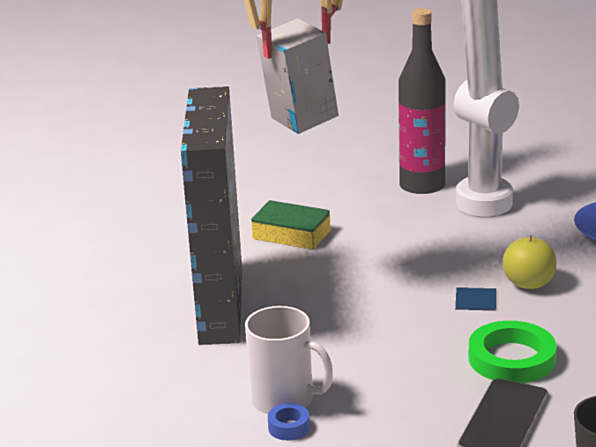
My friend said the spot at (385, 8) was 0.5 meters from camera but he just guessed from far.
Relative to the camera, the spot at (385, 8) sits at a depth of 3.1 meters.
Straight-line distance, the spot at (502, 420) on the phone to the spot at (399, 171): 0.7 meters.
